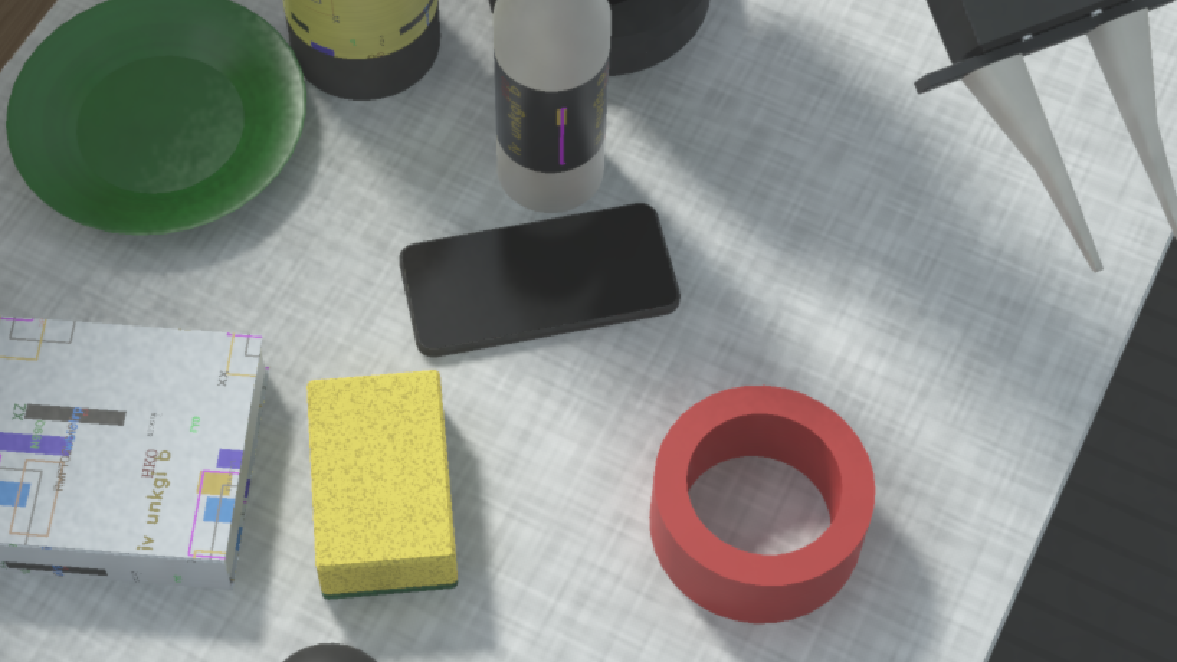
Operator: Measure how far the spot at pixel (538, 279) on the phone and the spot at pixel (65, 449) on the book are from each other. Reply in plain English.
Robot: approx 0.266m
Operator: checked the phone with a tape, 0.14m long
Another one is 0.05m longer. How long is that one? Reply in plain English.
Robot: Going by the figure you gave, it's 0.19m.
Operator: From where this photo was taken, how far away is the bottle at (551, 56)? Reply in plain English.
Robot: Depth: 1.045m.
